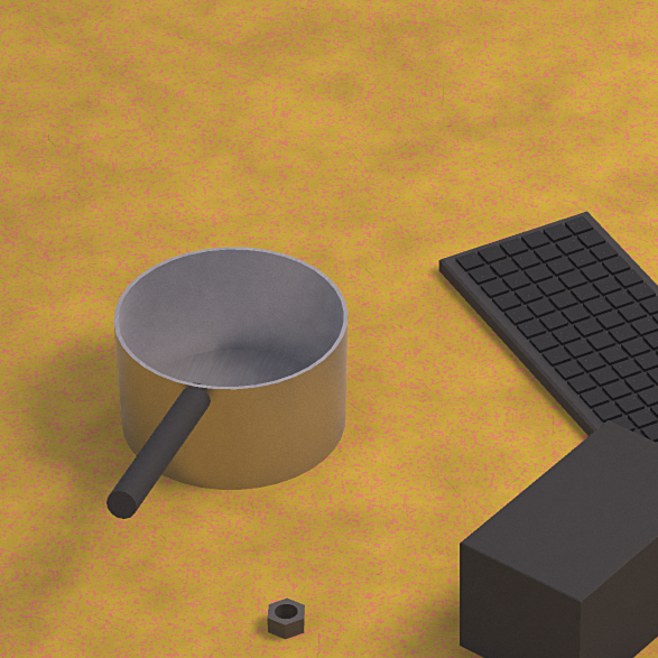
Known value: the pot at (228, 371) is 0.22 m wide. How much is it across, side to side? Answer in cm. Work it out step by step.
Actual size ≈ 22.0 cm (from the question)
No estimate is needed, so the answer is 22.0 cm.
